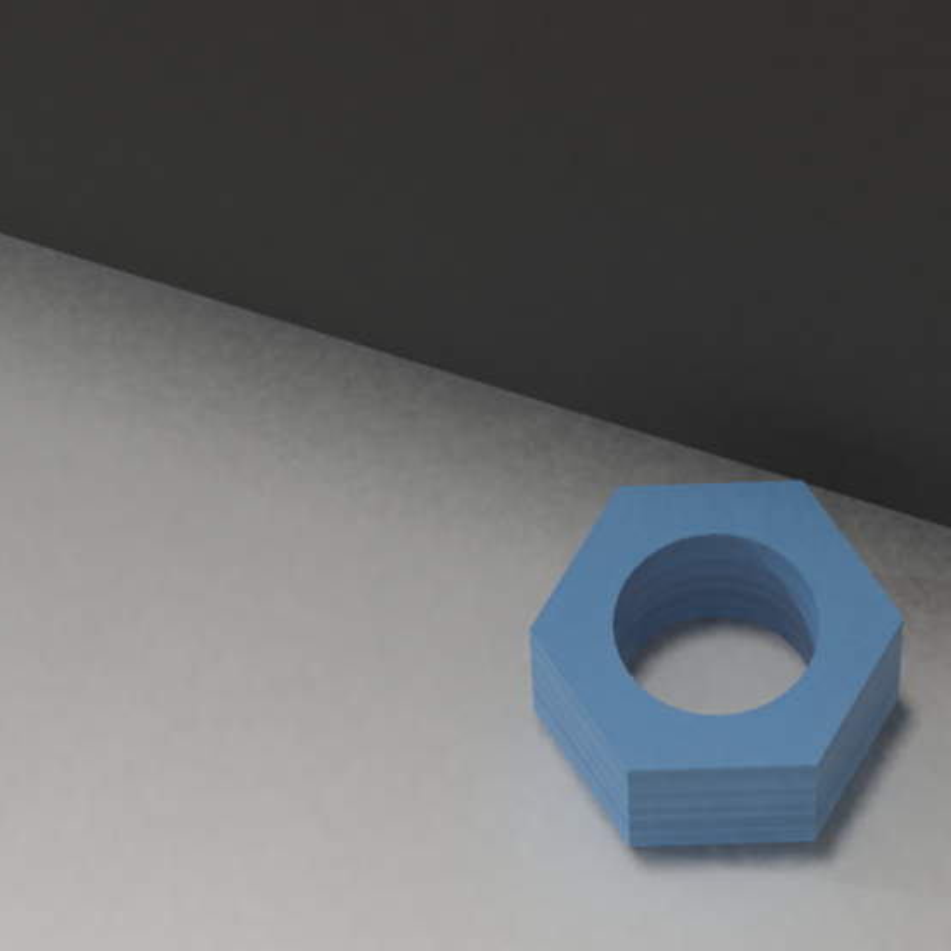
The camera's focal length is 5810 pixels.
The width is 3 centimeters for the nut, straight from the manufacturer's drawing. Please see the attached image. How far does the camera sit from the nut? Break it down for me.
True size = 3.0 cm (your figure)
Edge pixels: (532, 669), (900, 658)
Size in the image = √((900 - 532)² + (669 - 658)²) = 368 px
Distance from the camera = focal length · true size / size in the image = 5810 · 3.0 / 368 = 47.4 cm
